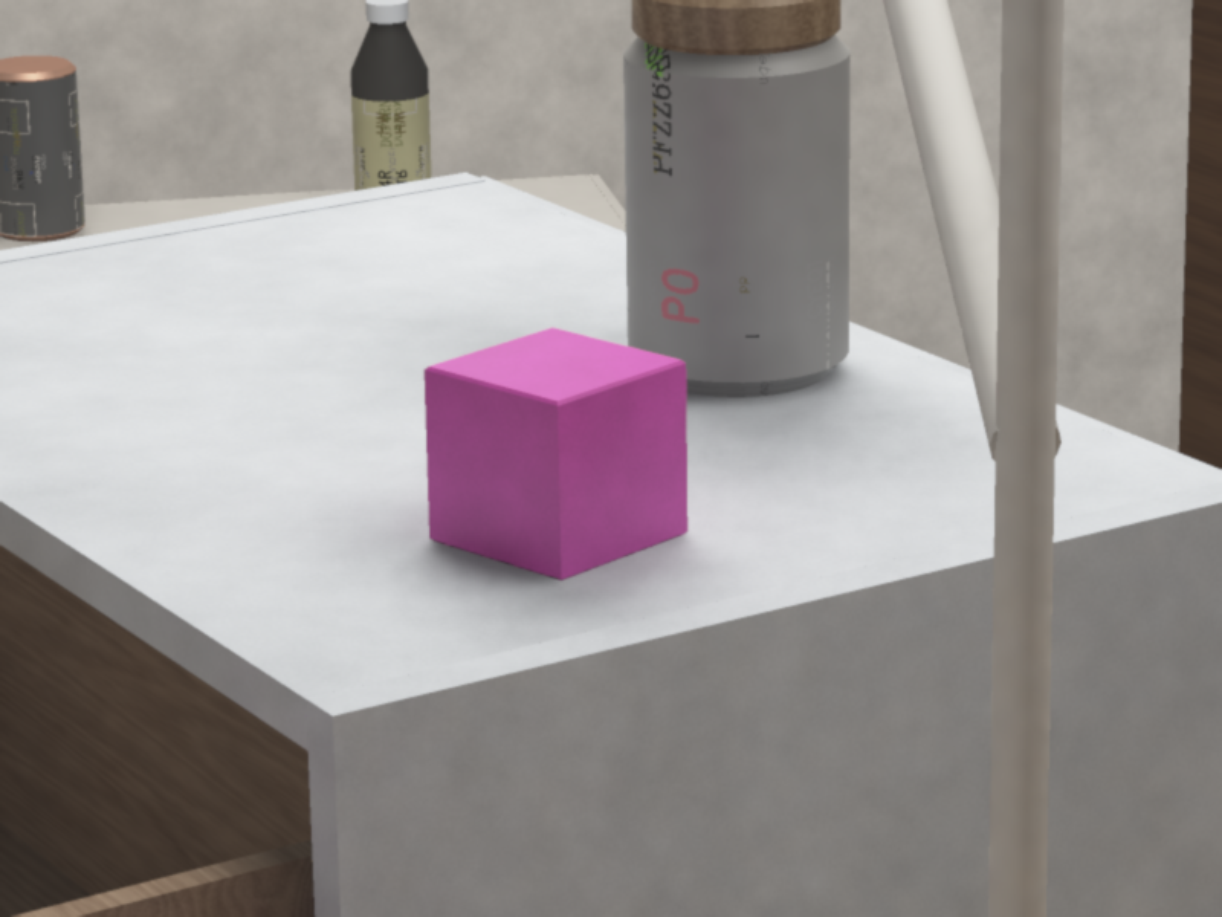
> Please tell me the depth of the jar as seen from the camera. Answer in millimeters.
I'd estimate 1073 mm.
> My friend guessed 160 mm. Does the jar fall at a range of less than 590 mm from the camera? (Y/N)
N
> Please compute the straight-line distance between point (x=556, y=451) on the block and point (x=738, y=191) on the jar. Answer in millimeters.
Around 148 mm, point to point.
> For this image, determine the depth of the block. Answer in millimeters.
It's 950 mm away.
